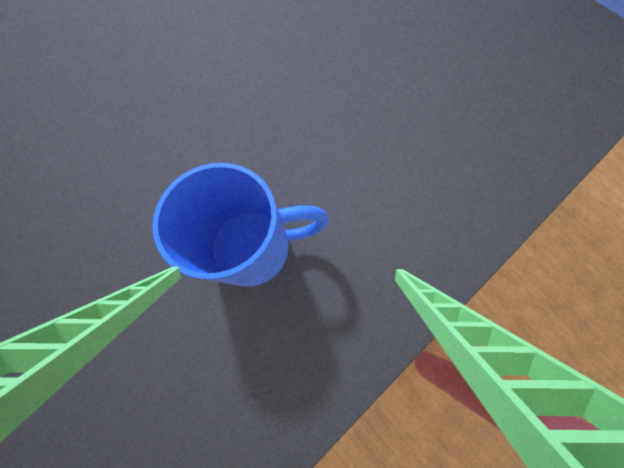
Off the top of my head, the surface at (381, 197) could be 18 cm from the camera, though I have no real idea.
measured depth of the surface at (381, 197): 24.6 cm.
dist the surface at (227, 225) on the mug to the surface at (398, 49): 30.7 cm.
